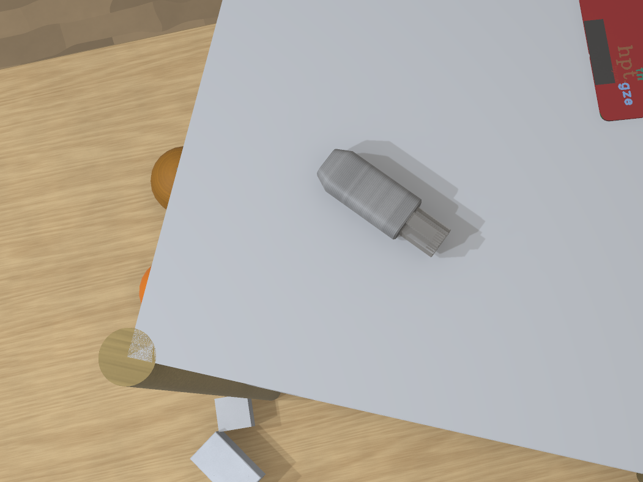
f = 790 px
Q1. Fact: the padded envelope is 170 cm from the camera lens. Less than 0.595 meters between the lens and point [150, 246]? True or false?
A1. False.

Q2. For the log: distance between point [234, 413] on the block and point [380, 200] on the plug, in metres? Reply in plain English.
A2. Somewhere around 0.561 meters.

